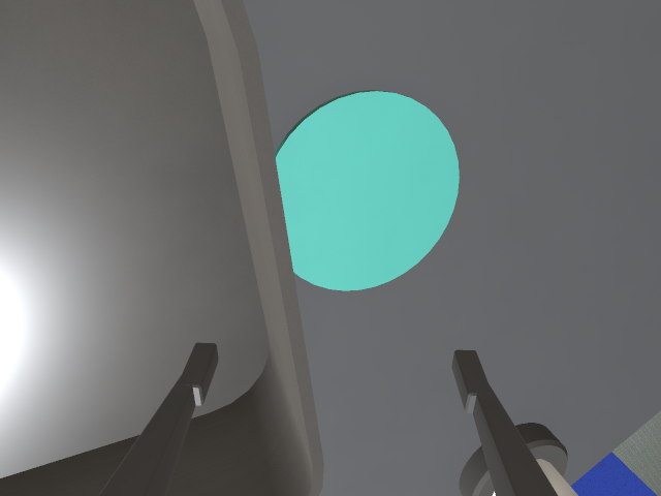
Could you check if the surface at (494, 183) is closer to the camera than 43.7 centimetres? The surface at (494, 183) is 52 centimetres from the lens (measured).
No.
